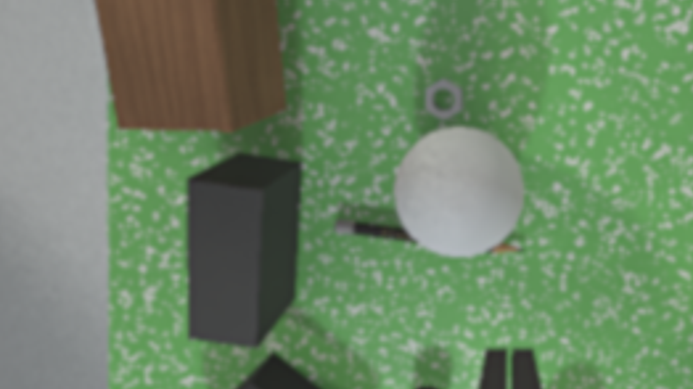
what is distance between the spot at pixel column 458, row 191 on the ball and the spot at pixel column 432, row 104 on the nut 5.7 centimetres
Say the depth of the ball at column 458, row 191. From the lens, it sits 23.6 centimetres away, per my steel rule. 23.6 centimetres
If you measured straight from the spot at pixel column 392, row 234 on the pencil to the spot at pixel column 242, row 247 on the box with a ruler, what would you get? 7 centimetres
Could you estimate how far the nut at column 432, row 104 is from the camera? 27.7 centimetres
